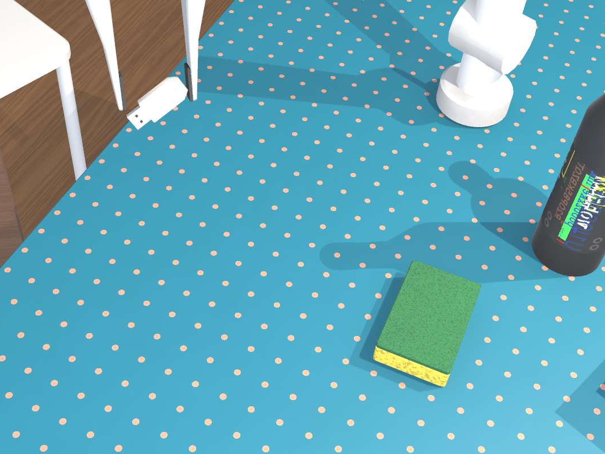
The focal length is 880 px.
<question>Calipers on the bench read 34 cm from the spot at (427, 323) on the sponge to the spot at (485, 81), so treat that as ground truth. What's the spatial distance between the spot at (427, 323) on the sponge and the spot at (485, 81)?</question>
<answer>34 cm</answer>
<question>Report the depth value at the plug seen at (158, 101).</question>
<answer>59.6 cm</answer>
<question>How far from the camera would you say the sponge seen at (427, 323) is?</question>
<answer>85.5 cm</answer>
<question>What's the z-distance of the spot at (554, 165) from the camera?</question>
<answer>104.9 cm</answer>
